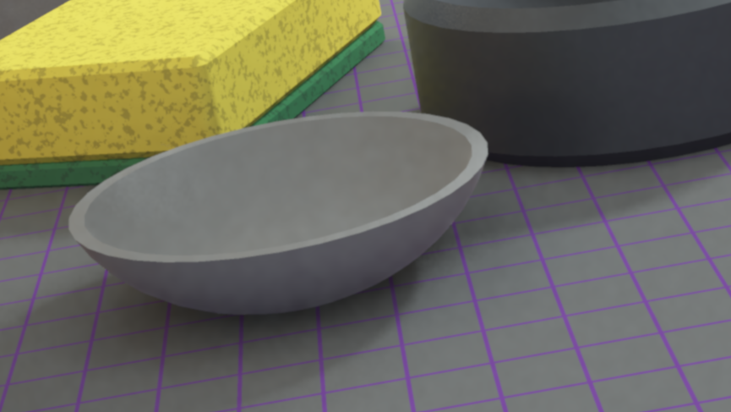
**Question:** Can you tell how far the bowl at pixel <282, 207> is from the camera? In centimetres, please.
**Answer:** approximately 40.8 cm

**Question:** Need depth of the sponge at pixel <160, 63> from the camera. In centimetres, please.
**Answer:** approximately 44.7 cm

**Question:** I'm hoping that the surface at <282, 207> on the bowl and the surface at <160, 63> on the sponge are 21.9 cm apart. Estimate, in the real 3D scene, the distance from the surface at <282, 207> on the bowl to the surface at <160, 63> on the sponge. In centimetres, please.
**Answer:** approximately 5.8 cm

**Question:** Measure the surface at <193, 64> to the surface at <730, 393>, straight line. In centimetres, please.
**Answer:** approximately 17.9 cm

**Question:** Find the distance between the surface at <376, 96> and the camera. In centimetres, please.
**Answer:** approximately 49.6 cm

